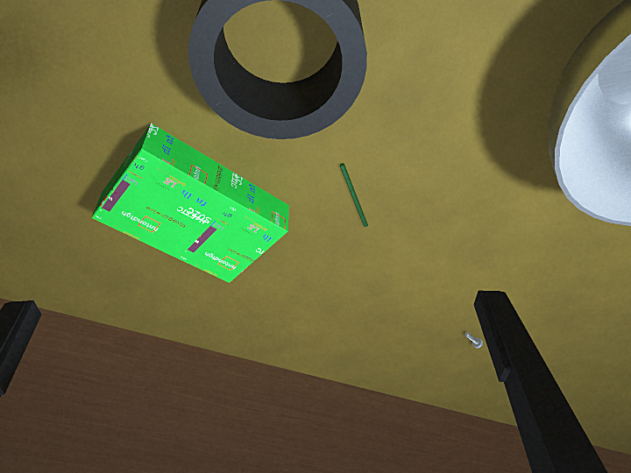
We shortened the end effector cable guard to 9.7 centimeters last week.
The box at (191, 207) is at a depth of 40.2 centimeters.
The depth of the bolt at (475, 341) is 59.6 centimeters.
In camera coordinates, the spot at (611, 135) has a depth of 38.1 centimeters.
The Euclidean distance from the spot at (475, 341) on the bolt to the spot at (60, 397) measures 237.6 centimeters.
